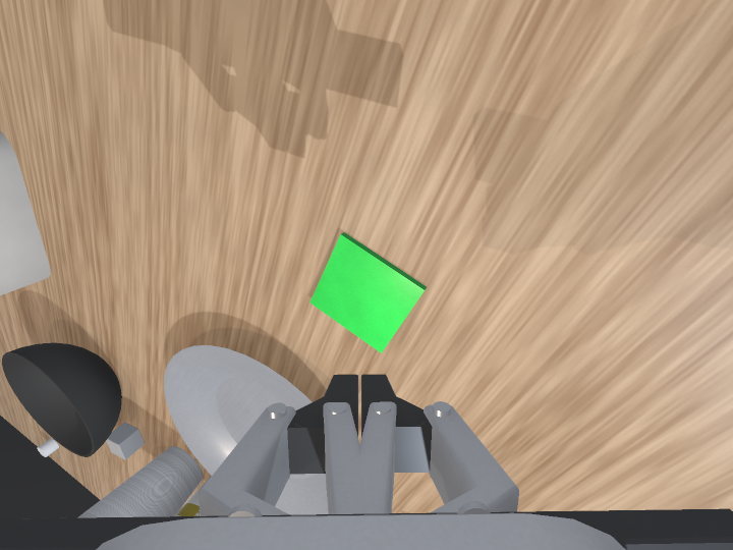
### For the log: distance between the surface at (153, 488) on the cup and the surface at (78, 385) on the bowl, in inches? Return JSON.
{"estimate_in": 5.2}

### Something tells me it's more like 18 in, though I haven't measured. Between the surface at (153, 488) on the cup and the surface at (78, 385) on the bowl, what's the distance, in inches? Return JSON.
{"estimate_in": 5.2}

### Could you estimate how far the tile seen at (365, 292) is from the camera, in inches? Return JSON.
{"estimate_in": 8.7}

